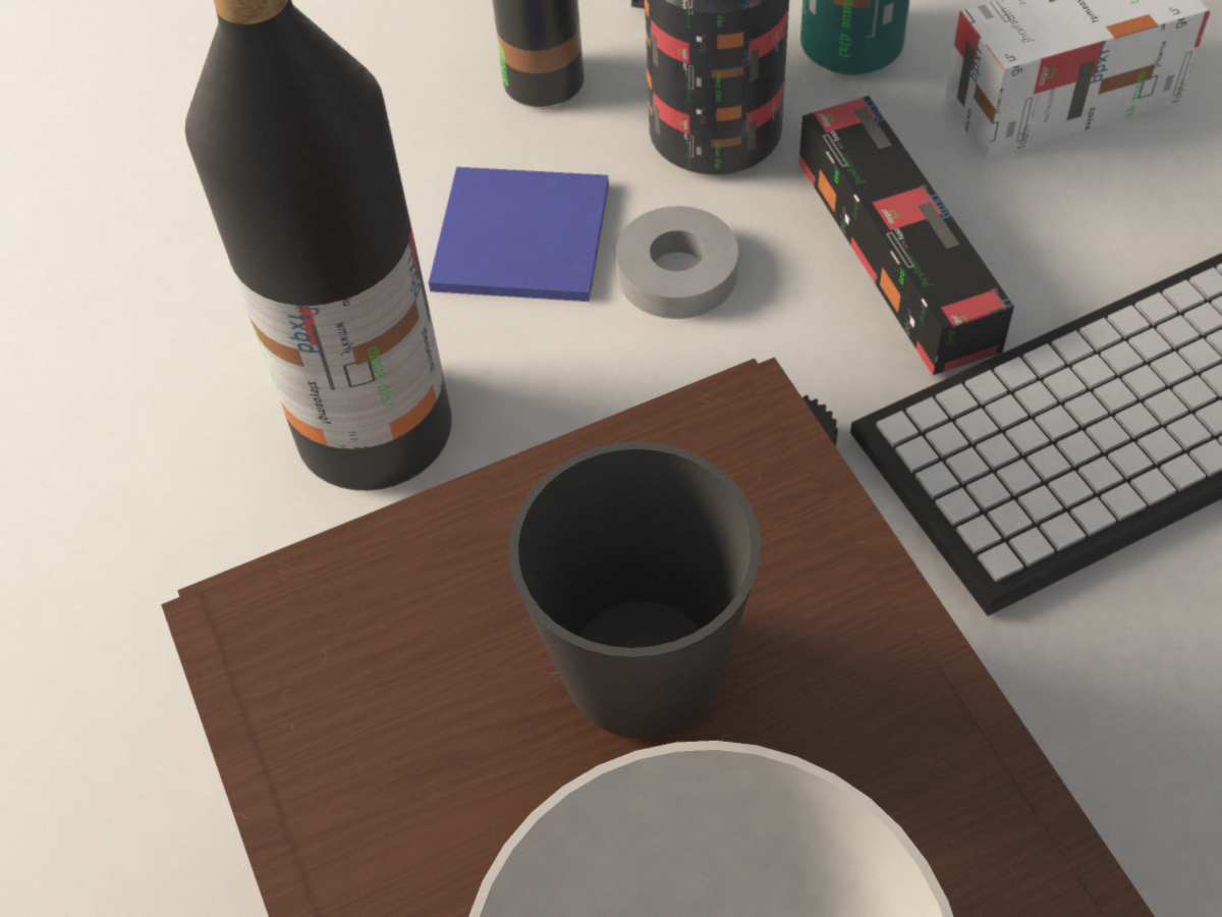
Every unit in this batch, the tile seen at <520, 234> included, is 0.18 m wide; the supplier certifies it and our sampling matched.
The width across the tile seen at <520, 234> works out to 0.18 m.
